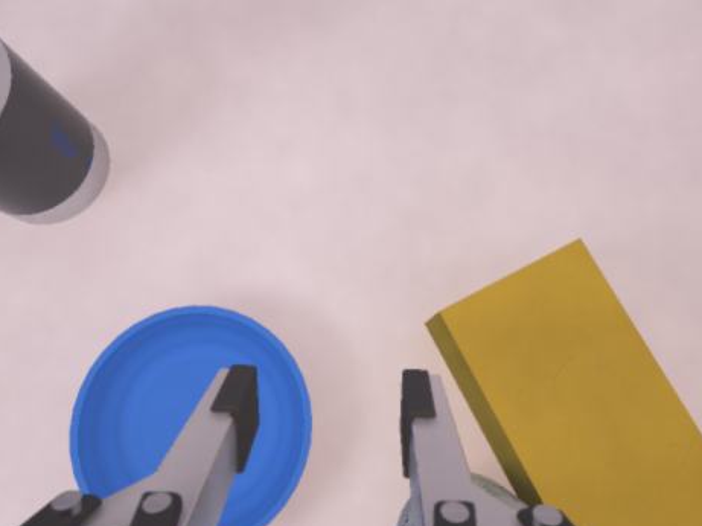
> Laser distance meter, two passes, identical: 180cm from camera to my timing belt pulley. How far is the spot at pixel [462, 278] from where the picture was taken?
23cm
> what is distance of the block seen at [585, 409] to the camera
17.5cm
